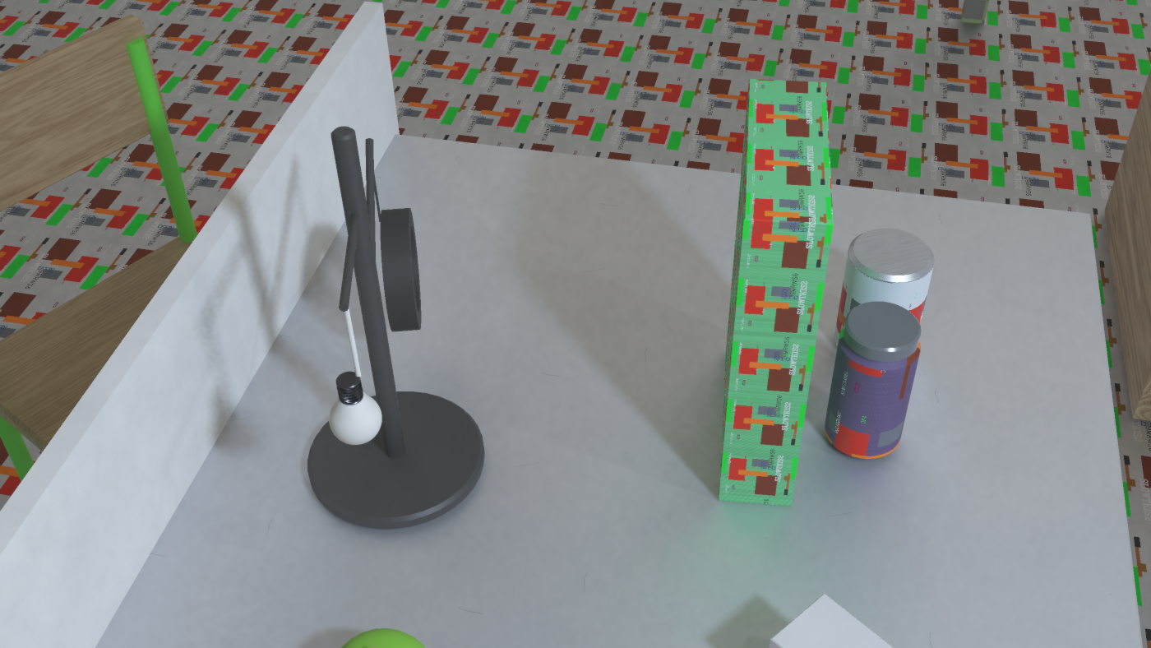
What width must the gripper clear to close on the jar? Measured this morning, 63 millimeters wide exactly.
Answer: 63 millimeters
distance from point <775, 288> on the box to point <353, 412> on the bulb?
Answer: 308 millimeters
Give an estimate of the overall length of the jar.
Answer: 138 millimeters
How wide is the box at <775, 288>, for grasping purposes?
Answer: 65 millimeters
